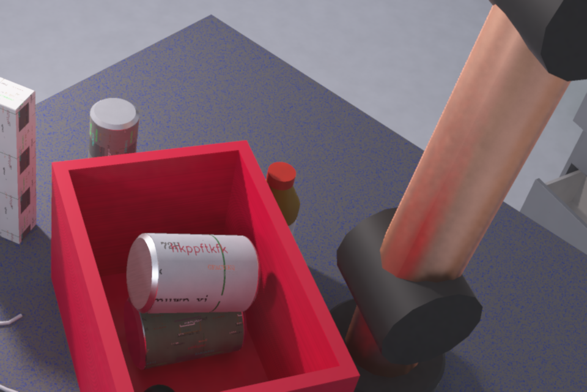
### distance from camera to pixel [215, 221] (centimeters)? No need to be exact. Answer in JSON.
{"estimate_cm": 105}

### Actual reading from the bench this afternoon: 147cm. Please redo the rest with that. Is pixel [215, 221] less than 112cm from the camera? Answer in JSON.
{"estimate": false}

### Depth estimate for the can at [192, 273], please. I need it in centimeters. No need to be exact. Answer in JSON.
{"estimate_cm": 123}

